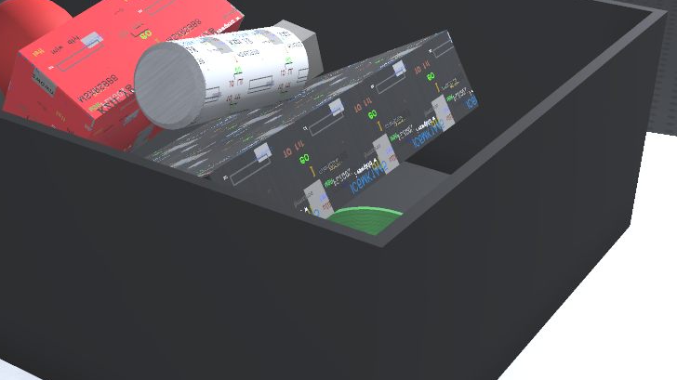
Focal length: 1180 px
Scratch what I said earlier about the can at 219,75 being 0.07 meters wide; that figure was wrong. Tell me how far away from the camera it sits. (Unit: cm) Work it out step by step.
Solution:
Actual span: about 5.1 cm
Endpoints: (211, 35), (231, 115)
Apparent span = sqrt((231 - 211)^2 + (115 - 35)^2) = 82 px
Depth = focal length * actual span / apparent span = 1180 * 5.1 / 82 = 73.4 cm
